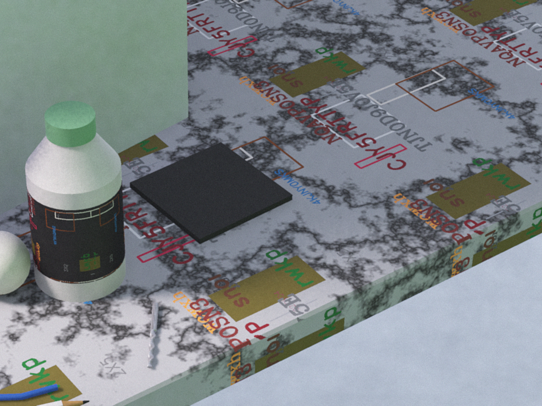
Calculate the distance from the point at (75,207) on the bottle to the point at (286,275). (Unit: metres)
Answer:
Close to 0.15 meters.
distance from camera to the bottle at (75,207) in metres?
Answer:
About 0.963 meters.
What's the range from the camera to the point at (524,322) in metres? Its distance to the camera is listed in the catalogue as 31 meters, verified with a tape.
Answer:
31 meters can't be right. It looks like about 2.343 meters.
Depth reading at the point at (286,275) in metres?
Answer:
Estimated at 1.032 meters.
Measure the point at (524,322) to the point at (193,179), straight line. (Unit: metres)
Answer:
1.321 meters or so.
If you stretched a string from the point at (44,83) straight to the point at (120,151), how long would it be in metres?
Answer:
About 0.104 meters.
